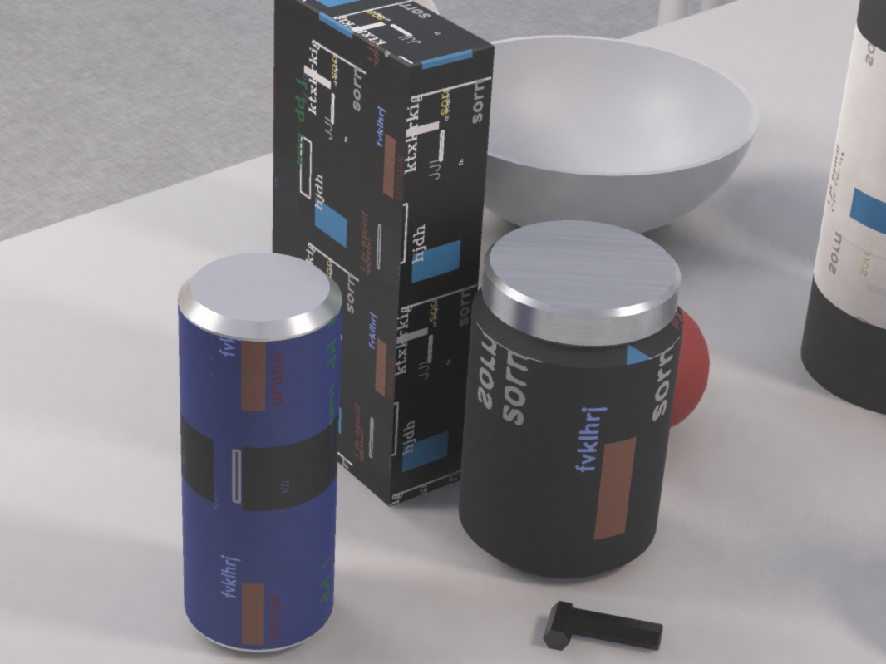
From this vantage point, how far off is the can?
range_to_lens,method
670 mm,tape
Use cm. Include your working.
Distance from the camera ≈ 67.0 cm (given)
So the depth is 67.0 cm.
